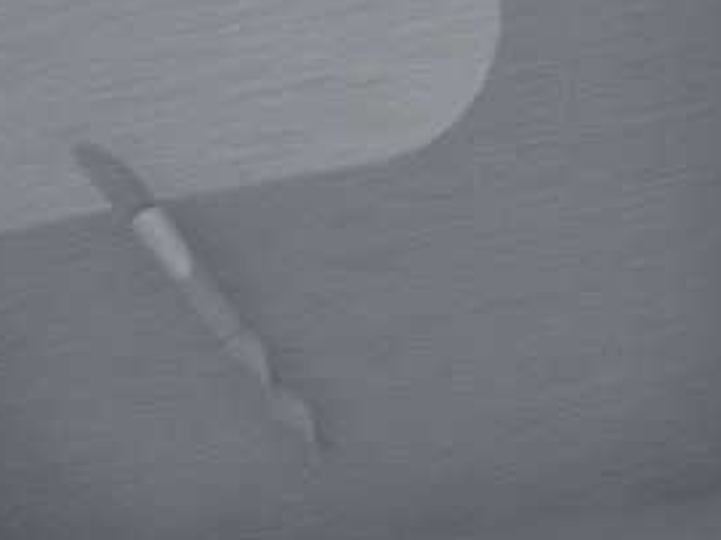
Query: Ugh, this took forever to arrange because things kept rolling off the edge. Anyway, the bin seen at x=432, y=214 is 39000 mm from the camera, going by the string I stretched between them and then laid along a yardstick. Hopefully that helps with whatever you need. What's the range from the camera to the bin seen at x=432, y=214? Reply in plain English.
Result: Roughly 155 mm. The 39000 mm figure must have the wrong number or unit.
